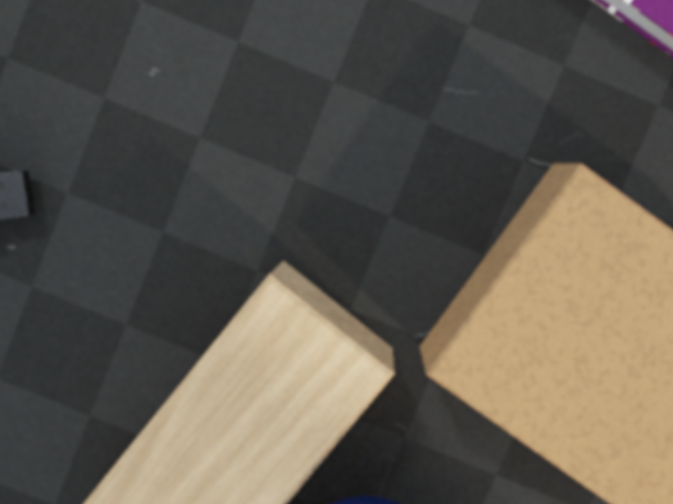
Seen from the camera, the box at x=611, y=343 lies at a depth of 17 cm.
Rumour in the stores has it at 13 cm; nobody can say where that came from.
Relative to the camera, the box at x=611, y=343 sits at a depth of 17 cm.
